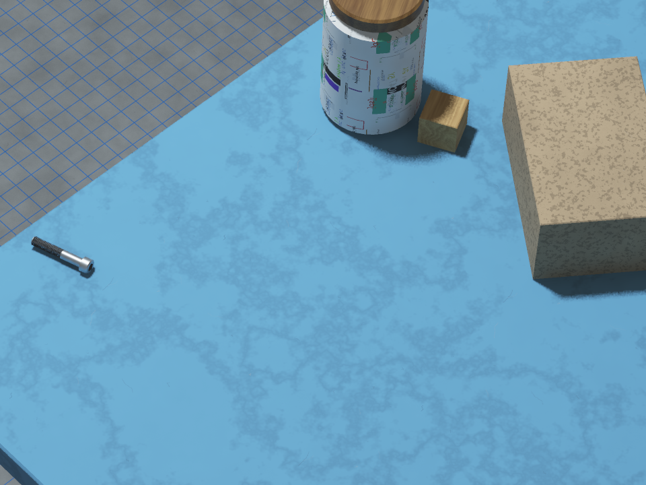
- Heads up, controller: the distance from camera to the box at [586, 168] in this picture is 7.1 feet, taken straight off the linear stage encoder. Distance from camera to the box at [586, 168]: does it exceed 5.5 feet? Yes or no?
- Yes
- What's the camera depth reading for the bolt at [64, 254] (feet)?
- 7.1 feet
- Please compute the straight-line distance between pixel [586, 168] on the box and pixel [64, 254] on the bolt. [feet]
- 1.3 feet
